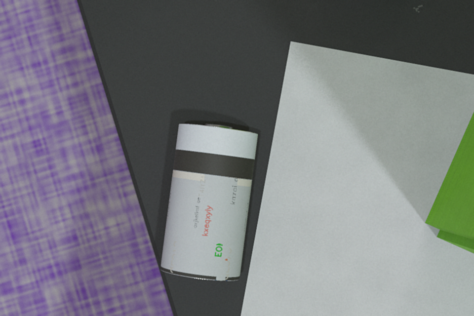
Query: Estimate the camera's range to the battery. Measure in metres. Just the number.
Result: 0.39
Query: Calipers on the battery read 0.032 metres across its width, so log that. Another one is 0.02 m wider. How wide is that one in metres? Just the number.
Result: 0.052
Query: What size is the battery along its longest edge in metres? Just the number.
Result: 0.062
